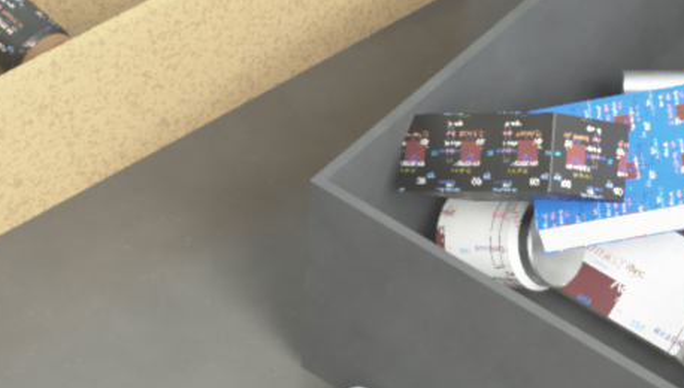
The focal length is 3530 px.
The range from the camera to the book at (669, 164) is 286 centimeters.
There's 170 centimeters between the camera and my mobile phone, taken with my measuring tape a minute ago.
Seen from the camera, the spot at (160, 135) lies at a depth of 313 centimeters.
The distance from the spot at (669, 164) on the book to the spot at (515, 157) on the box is 14 centimeters.
